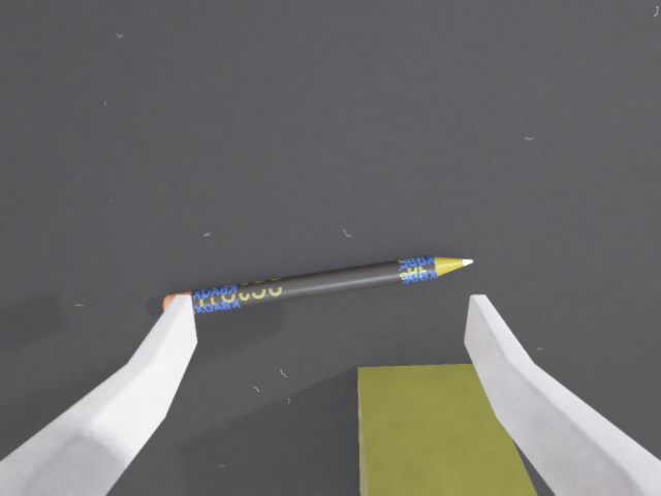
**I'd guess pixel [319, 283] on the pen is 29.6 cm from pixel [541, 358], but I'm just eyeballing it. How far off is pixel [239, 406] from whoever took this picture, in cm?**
20

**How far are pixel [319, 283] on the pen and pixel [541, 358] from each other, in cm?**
9.5

